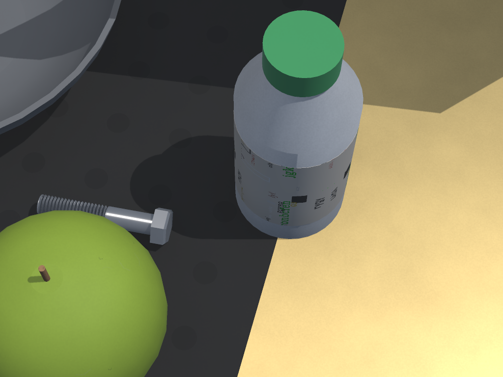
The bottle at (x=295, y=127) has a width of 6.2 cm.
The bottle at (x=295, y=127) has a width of 6.2 cm.
